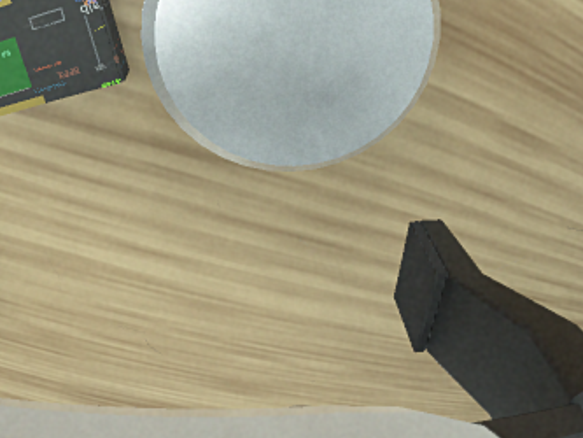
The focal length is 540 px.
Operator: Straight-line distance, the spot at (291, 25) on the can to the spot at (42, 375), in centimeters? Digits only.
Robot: 20.9
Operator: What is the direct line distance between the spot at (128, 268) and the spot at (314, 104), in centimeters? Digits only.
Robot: 11.1
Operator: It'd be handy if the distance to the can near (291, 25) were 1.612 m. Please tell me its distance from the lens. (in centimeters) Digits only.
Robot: 13.4
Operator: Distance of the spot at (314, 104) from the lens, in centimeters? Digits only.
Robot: 14.8
